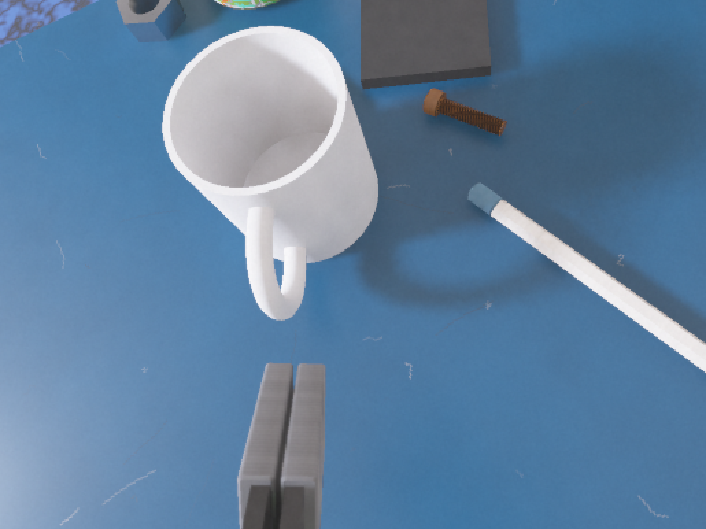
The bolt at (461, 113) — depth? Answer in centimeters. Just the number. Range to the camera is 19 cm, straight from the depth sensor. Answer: 19
